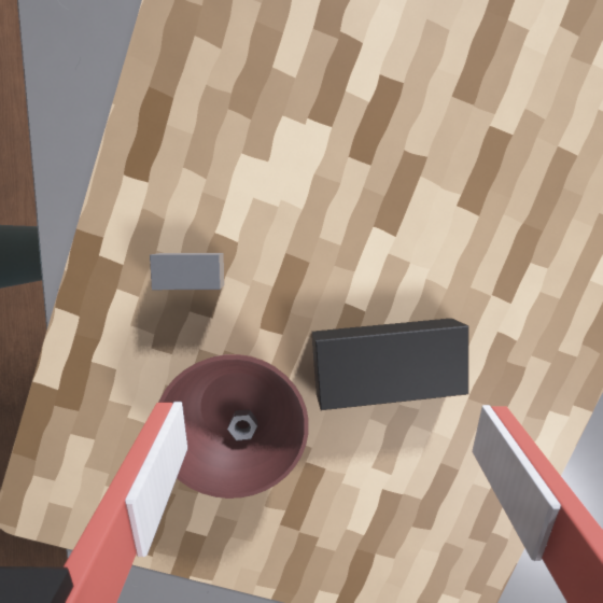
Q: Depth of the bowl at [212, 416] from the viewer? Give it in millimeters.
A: Maybe 301 millimetres.
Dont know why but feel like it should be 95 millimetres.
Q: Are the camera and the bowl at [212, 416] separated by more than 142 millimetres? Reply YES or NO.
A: YES
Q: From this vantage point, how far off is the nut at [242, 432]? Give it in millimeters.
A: It's 299 millimetres away.
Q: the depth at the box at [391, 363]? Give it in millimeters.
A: Roughly 279 millimetres from the viewpoint.
